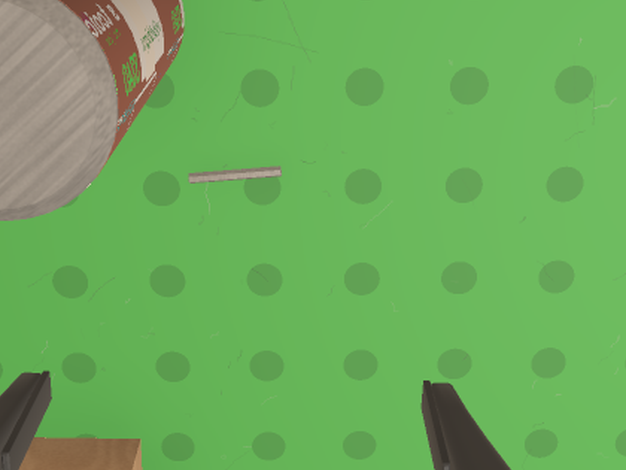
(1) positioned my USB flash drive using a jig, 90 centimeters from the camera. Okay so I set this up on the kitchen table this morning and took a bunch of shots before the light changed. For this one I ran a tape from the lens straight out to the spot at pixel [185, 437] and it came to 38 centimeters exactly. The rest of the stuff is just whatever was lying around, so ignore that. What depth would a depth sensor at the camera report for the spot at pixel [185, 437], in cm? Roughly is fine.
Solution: 38 centimeters
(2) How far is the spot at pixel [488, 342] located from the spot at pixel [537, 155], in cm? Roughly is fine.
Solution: 8 centimeters
